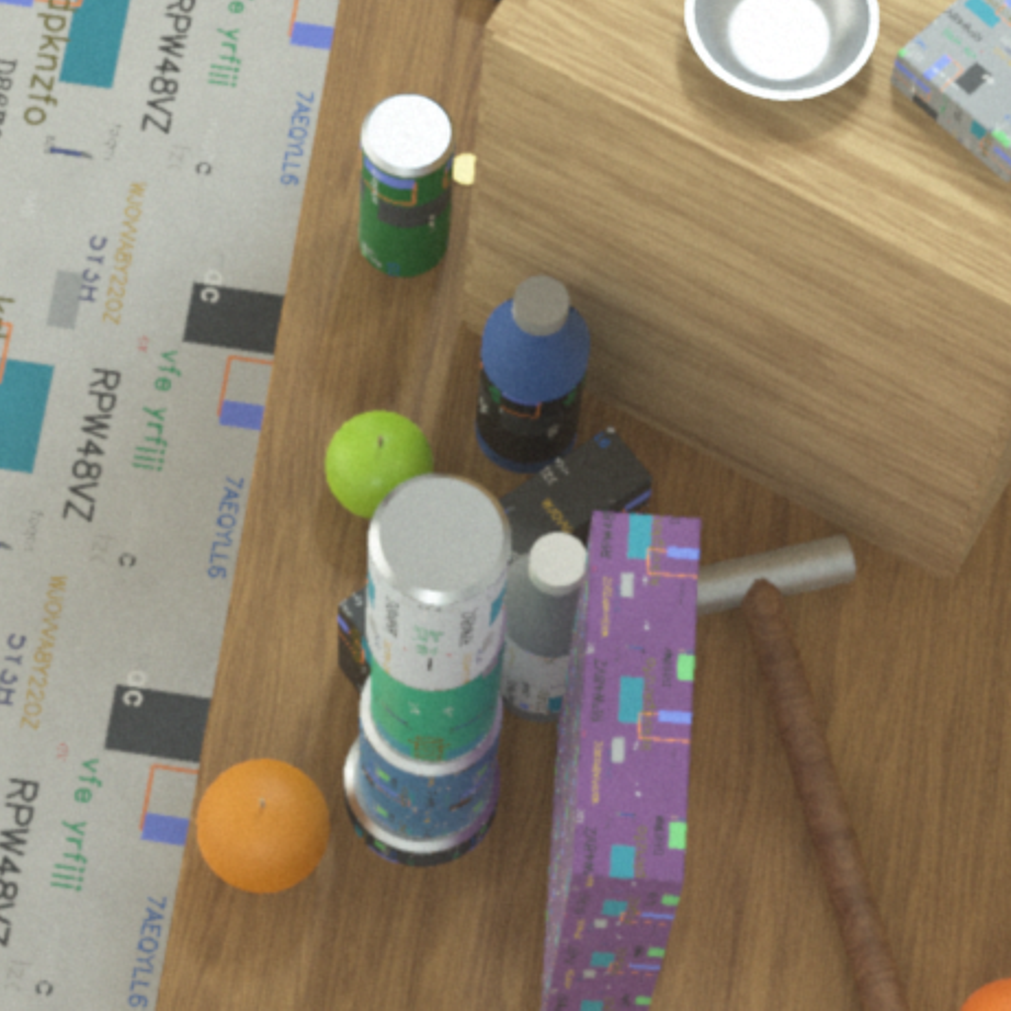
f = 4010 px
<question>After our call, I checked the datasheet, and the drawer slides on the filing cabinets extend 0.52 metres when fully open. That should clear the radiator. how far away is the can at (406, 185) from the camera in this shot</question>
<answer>approximately 2.24 metres</answer>
